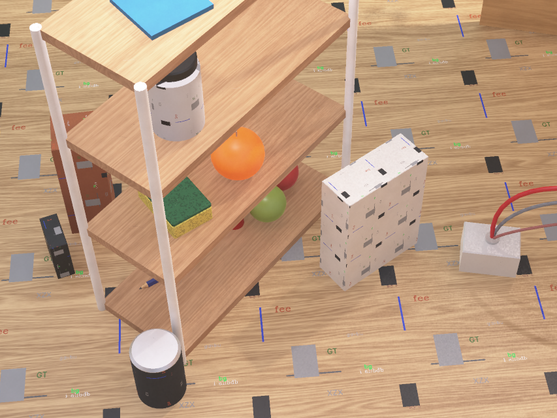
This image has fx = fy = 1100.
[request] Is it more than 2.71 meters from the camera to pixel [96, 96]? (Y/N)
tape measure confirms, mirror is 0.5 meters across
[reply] N.
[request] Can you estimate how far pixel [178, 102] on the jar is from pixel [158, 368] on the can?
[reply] 0.4 meters.
